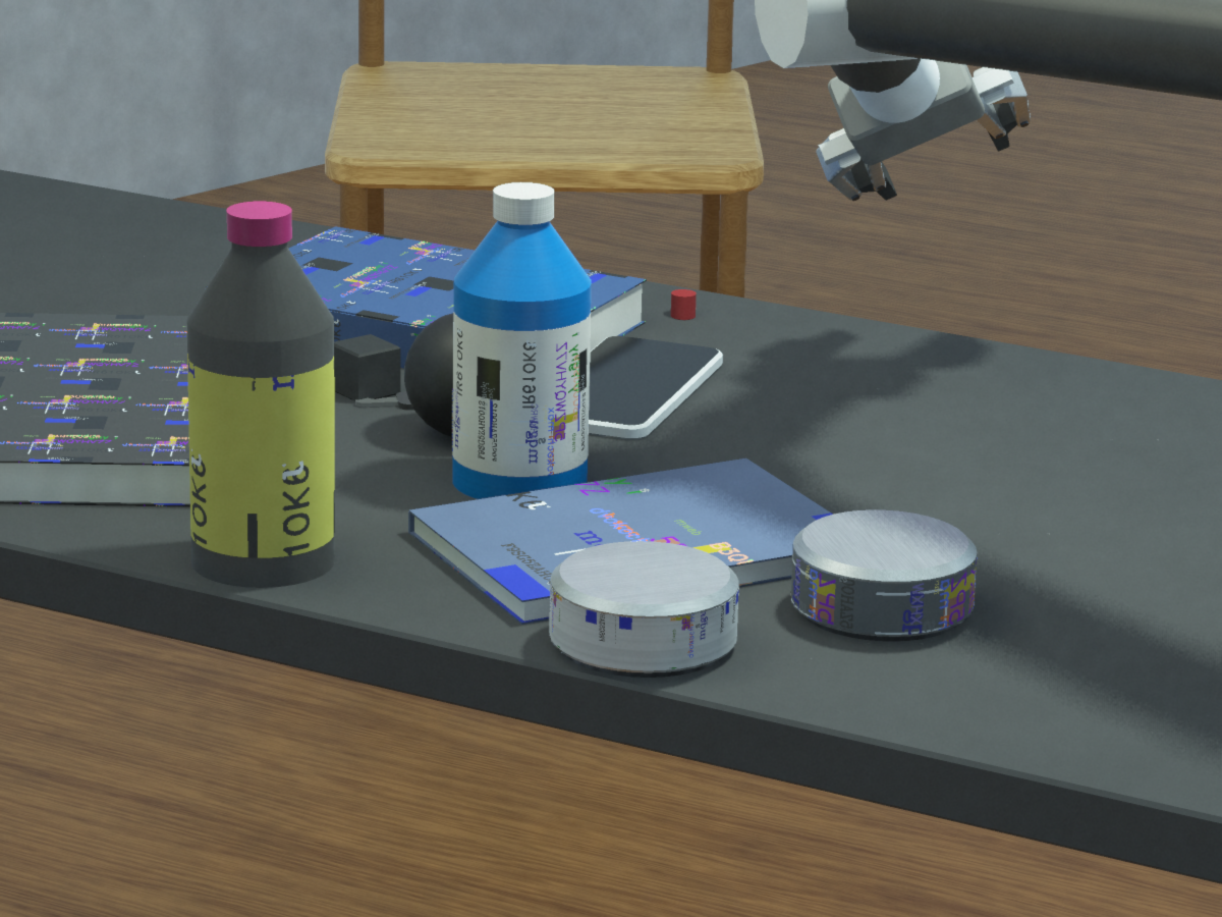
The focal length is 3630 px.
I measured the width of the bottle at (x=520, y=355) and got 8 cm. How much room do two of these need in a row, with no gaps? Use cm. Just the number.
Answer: 16
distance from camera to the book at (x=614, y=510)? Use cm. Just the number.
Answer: 209
